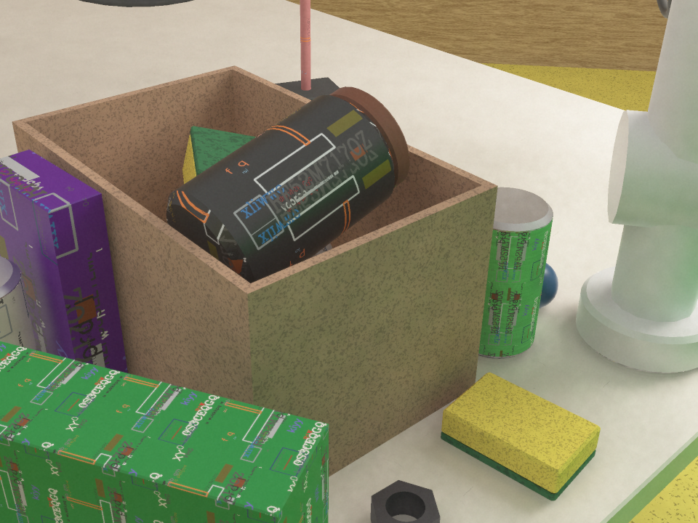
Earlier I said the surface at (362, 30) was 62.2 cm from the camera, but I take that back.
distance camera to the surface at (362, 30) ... 142.6 cm
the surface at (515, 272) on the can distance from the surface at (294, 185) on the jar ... 20.7 cm
